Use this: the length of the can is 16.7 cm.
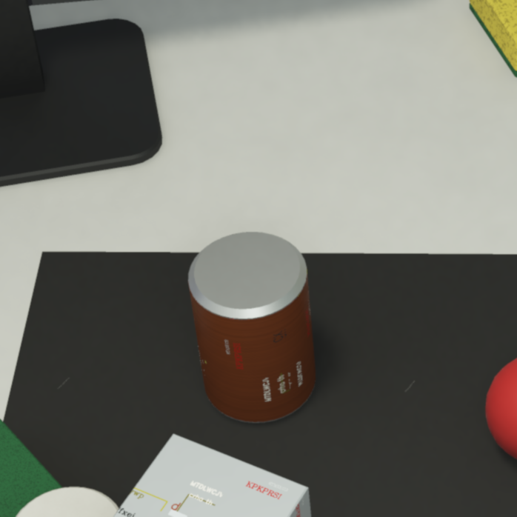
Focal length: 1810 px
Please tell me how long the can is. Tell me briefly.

You said it's 16.7 cm.

